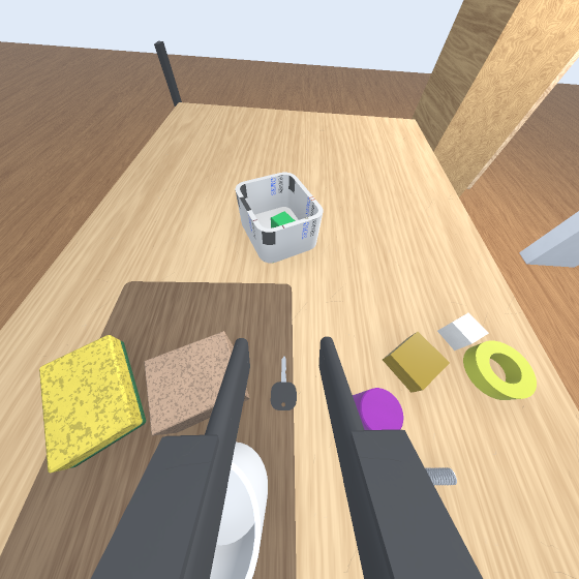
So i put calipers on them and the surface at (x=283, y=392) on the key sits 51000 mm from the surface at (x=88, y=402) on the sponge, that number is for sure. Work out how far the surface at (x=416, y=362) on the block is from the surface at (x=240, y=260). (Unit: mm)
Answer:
Approx. 254 mm.
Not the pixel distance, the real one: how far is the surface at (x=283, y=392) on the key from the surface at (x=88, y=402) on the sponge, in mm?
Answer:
Roughly 176 mm. The 51000 mm figure must have the wrong number or unit.
